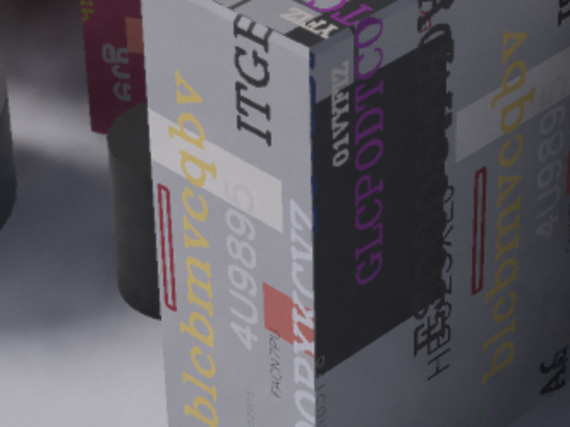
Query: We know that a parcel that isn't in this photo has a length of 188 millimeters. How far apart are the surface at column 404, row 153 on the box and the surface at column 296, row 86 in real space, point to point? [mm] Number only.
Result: 22
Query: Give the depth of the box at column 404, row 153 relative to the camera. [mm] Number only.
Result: 266
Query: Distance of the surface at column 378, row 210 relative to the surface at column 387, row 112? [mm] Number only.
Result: 13
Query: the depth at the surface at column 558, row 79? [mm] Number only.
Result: 284
